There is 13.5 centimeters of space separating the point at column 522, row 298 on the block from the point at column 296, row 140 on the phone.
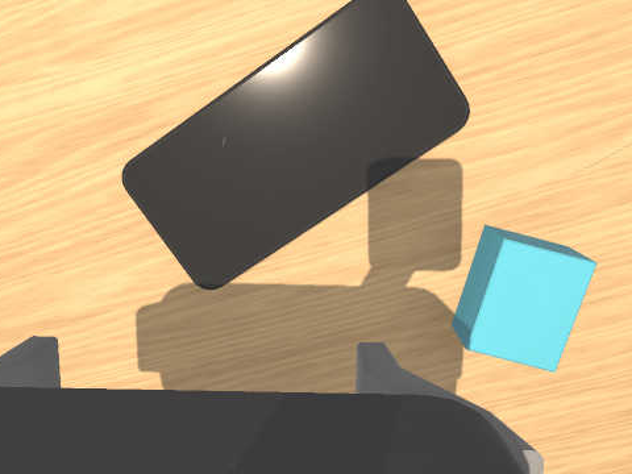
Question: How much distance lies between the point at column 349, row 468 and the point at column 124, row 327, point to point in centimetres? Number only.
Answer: 27.5

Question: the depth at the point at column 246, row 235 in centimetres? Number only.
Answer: 31.1

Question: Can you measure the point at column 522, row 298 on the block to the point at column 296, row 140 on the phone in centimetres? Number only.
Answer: 13.5

